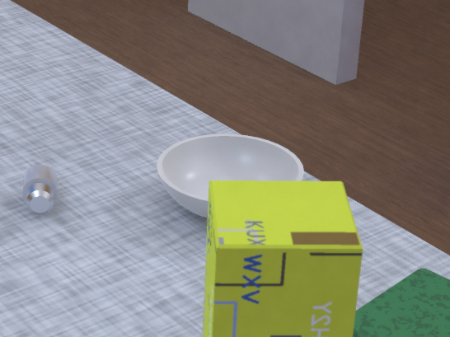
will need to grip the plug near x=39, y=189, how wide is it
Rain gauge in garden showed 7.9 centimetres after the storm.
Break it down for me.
Distance ≈ 74.1 cm
Edges: (23, 189), (57, 189)
Apparent size = 57 − 23 = 34 px
Focal length ≈ 1250 px
Actual size = distance × apparent size ÷ focal length = 74.1 × 34 ÷ 1250 = 2.0 cm
